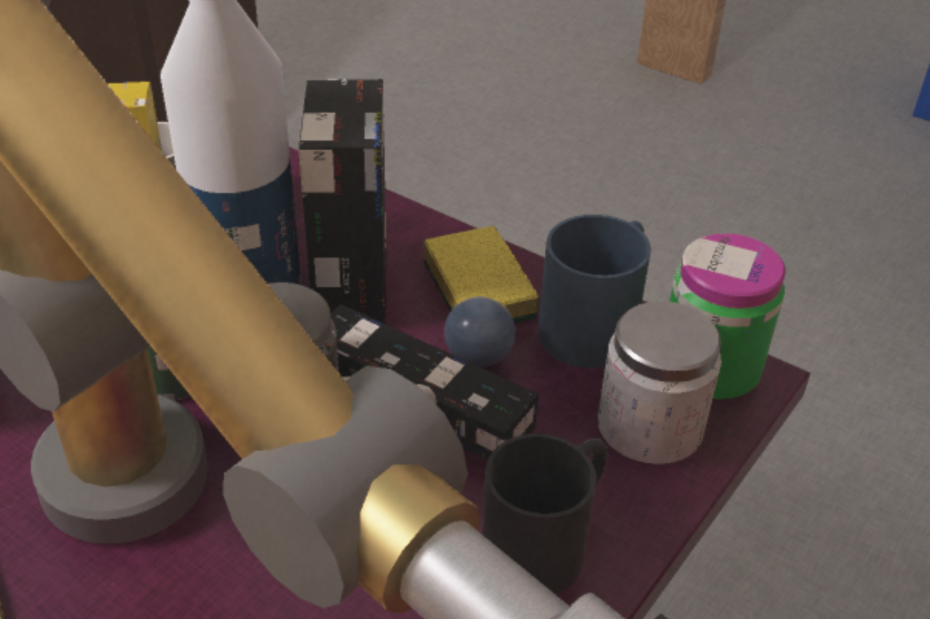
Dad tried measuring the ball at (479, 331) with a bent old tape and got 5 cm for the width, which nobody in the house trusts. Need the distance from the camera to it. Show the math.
Actual size ≈ 5.4 cm
Edge pixels: (448, 315), (511, 344)
Size in pixels = √((511 − 448)² + (344 − 315)²) = 69 px
Focal length ≈ 1150 px
Distance from the camera = focal length × actual size / size in pixels = 1150 × 5.4 / 69 = 90.0 cm
